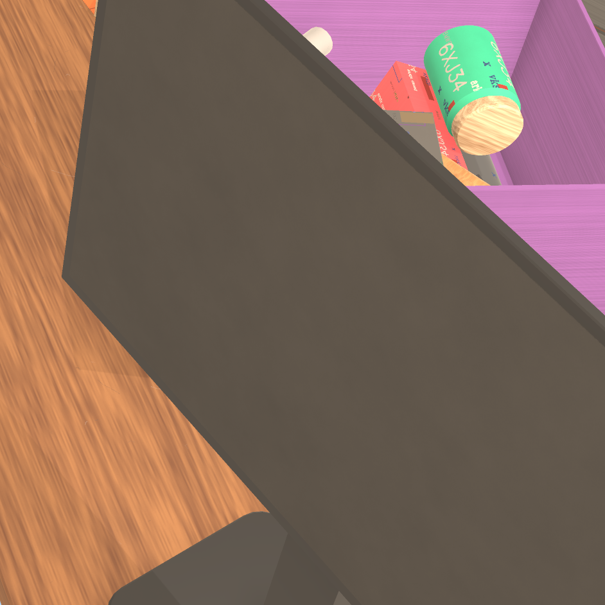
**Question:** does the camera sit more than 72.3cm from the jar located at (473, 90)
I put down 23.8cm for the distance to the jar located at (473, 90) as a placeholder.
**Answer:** Yes.

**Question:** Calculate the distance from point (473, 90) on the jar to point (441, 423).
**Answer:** Approximately 55cm.

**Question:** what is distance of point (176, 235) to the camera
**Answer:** Approximately 108.4cm.

